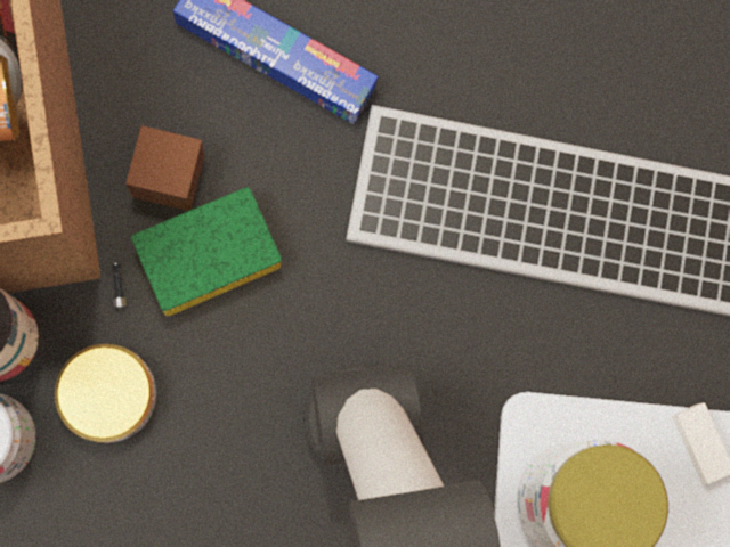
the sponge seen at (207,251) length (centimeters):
11.4
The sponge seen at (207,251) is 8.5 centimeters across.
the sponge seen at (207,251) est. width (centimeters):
8.5
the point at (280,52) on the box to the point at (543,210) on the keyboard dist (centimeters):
31
